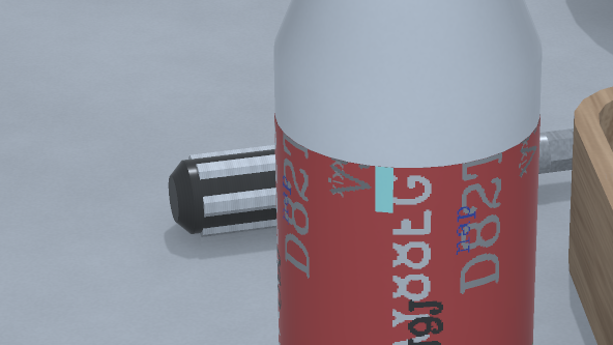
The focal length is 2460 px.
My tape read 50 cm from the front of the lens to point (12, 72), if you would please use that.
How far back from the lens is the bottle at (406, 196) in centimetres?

32.2 cm.

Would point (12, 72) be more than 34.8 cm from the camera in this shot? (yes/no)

Yes.

